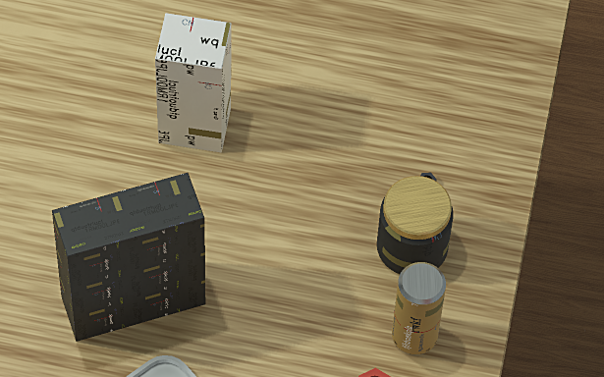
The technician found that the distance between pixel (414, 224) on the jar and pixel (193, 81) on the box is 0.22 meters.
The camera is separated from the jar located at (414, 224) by 2.22 meters.
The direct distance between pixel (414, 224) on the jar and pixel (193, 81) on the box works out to 0.22 meters.
